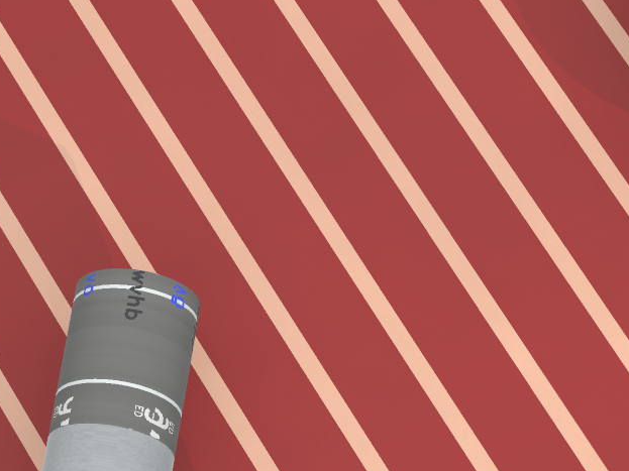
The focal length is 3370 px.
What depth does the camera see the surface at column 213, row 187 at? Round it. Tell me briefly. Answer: About 92 cm from the camera.
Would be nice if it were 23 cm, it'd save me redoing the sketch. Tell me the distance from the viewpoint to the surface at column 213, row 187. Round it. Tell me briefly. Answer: Approximately 92 cm.
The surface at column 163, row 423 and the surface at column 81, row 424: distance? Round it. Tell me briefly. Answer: It comes to 2 cm.
